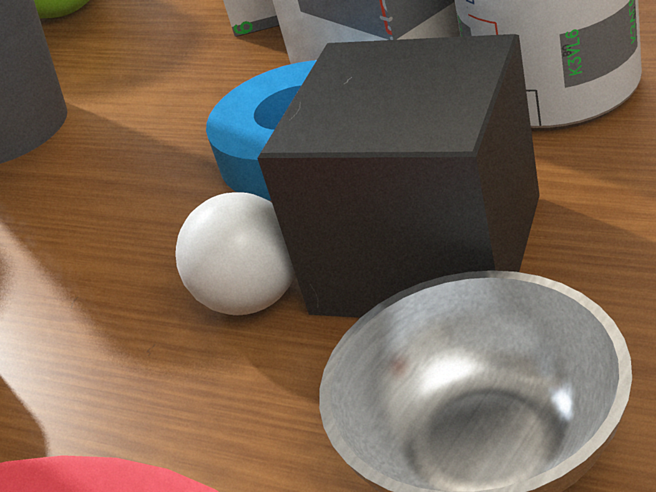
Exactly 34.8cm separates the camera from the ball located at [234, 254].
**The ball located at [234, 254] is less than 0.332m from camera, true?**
no

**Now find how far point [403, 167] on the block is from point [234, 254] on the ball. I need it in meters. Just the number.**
0.071

